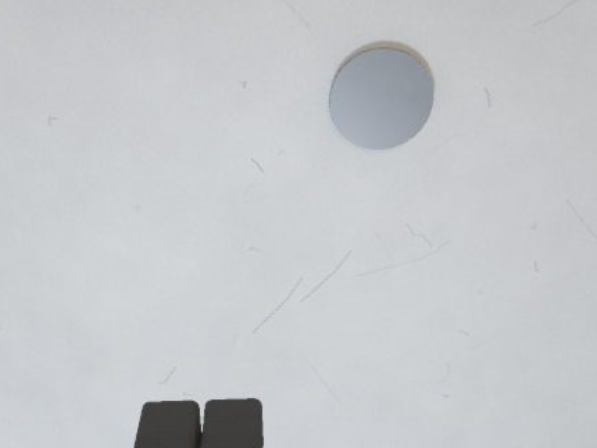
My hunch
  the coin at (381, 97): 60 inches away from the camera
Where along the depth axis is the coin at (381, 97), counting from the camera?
7 inches
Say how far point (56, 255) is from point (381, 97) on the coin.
4 inches
